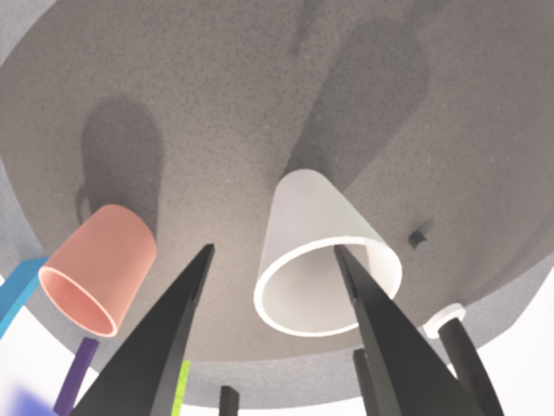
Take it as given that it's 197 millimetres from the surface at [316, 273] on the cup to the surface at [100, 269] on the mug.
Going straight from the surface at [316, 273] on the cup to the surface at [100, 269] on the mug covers 197 millimetres.
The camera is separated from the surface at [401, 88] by 180 millimetres.
